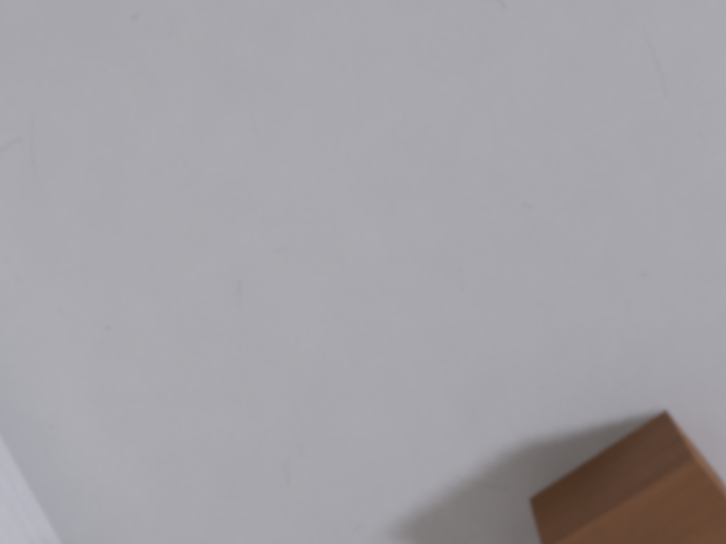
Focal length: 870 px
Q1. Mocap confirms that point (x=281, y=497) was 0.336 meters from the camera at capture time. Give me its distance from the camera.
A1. That's given as 0.336 meters.

